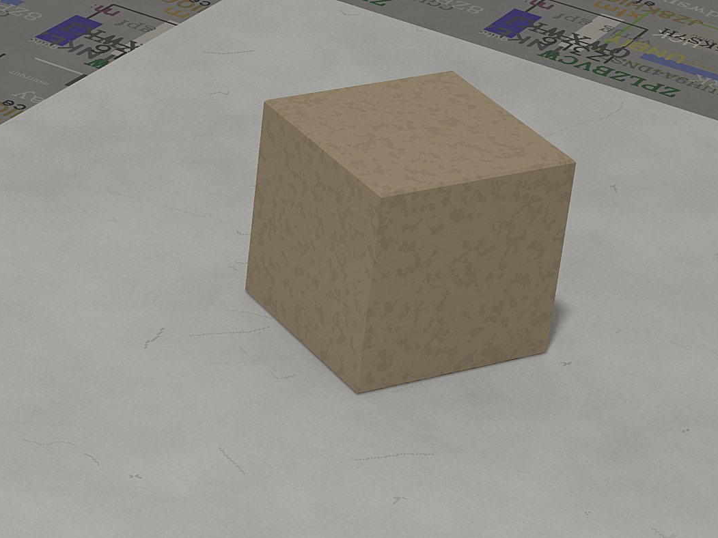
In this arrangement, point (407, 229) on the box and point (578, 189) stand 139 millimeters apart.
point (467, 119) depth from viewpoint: 722 millimeters
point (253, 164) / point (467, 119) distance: 105 millimeters
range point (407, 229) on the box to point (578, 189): 139 millimeters
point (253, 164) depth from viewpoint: 810 millimeters
